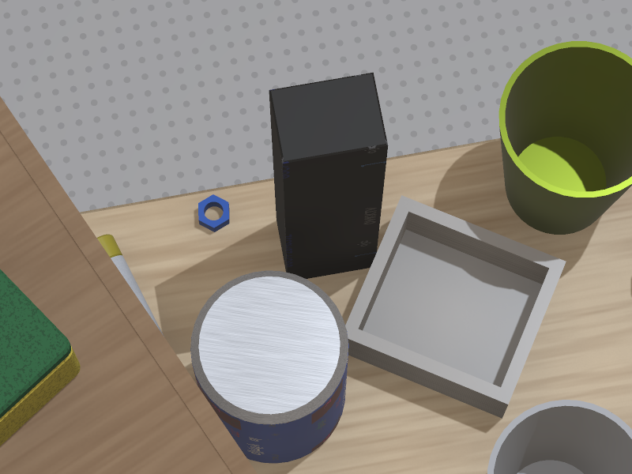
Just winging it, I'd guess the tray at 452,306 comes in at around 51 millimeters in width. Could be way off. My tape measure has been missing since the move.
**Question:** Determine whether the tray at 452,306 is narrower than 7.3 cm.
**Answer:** no

